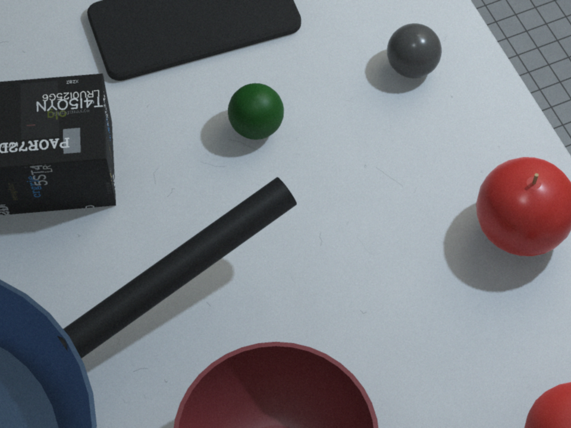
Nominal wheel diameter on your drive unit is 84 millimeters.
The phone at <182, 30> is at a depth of 1020 millimeters.
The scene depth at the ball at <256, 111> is 951 millimeters.
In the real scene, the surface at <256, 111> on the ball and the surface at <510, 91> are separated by 193 millimeters, point to point.
